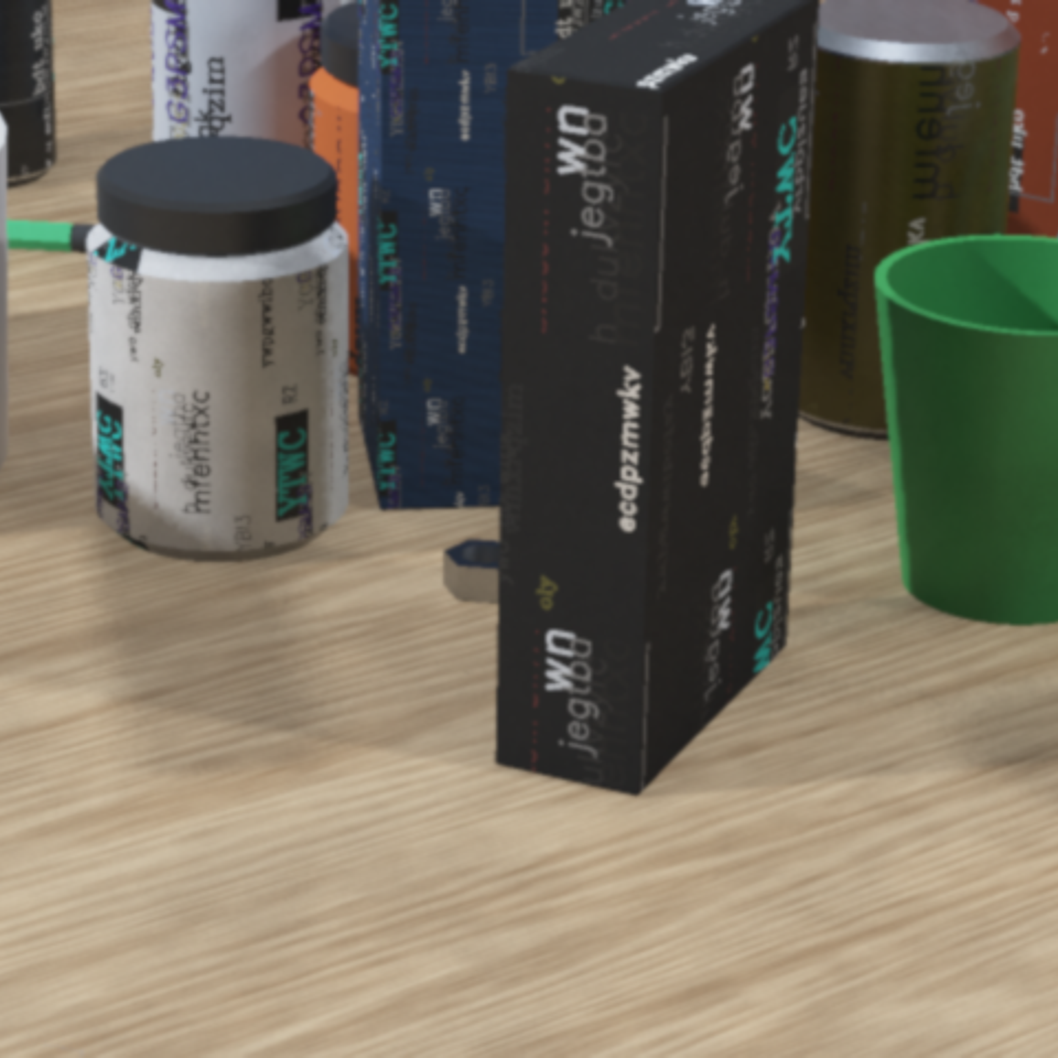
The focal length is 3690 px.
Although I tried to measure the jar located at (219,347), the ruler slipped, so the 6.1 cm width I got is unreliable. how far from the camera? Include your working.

Physical size ≈ 6.9 cm
Opposite edges: (91, 349), (347, 349)
Size in the image = 347 − 91 = 256 px
Distance = focal length × physical size ÷ size in the image = 3690 × 6.9 ÷ 256 = 99.5 cm
